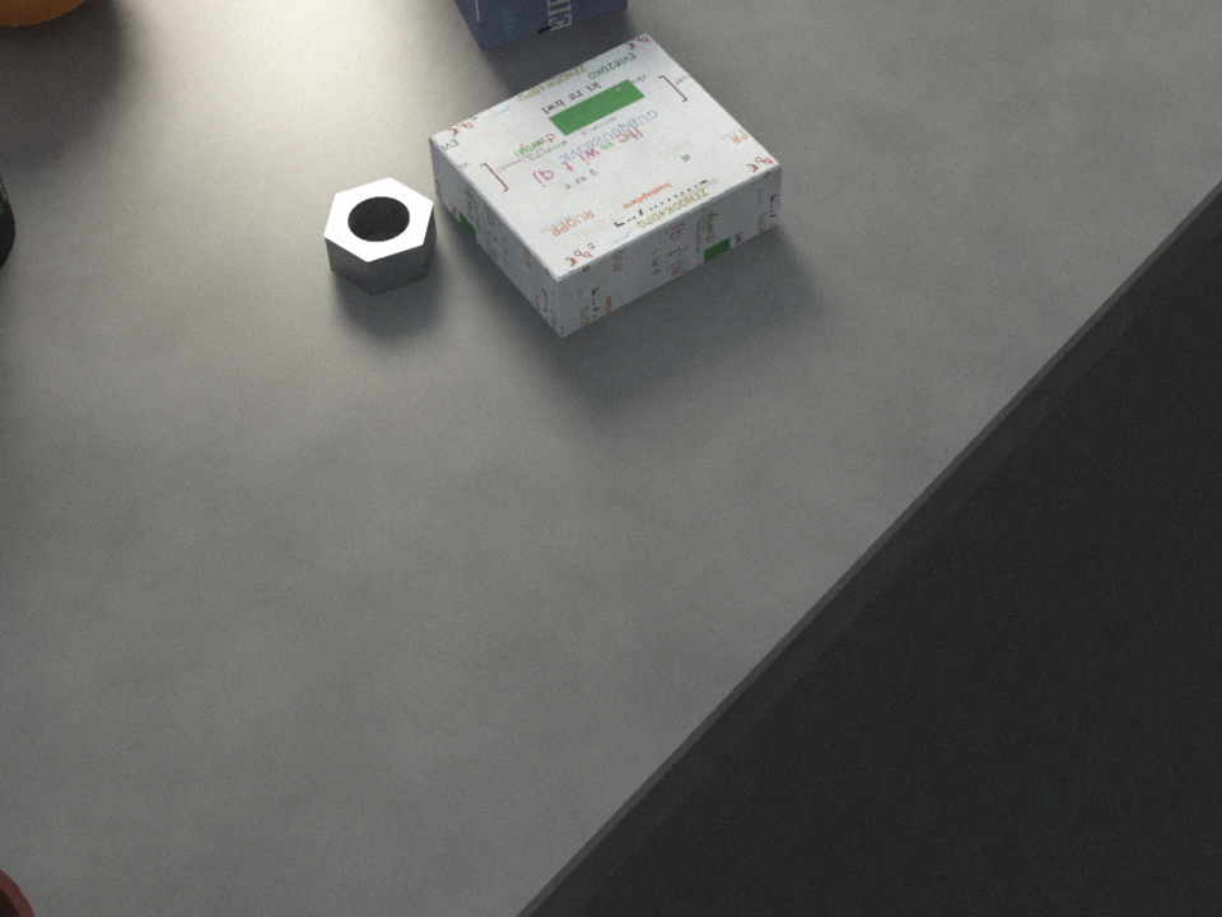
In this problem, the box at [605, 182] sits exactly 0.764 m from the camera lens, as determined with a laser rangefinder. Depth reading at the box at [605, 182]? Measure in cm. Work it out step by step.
Depth ≈ 76.4 cm (your figure)
Answer: 76.4 cm
